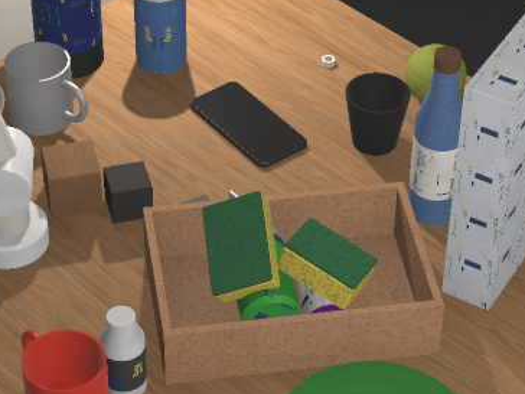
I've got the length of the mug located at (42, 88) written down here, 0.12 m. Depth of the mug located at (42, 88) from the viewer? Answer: 2.23 m
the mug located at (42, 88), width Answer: 0.08 m
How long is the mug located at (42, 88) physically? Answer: 0.12 m
